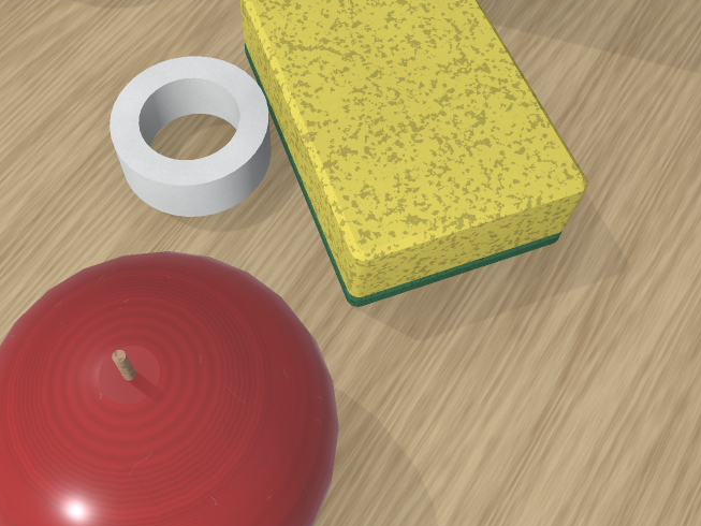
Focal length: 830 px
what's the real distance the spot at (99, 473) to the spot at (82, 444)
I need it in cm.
0.6
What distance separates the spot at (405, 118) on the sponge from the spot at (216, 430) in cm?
11.9
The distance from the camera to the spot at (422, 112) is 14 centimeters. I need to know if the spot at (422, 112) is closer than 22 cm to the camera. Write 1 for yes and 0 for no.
1
